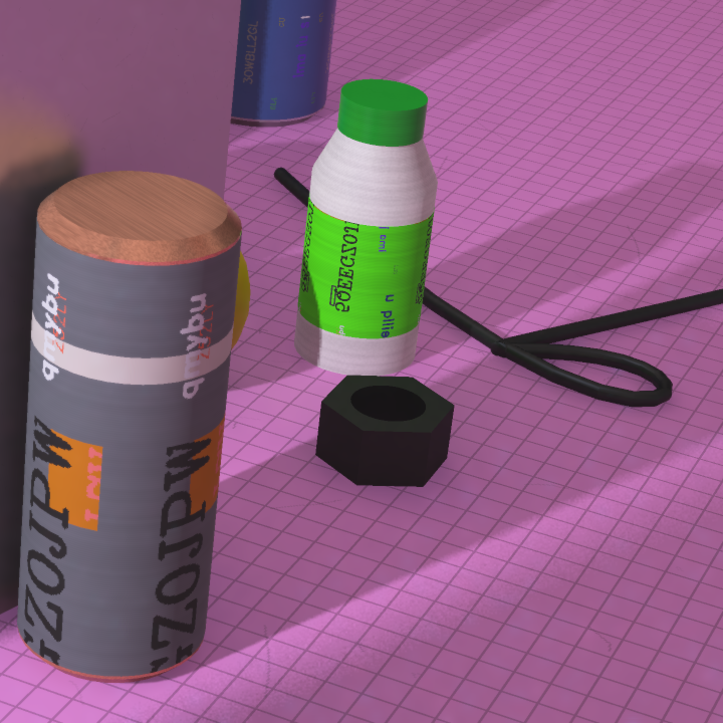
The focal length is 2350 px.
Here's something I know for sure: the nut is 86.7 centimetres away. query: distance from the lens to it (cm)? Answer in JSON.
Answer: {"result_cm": 86.7}
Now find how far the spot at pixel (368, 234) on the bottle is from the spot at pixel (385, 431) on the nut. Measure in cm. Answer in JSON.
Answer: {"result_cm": 9.7}
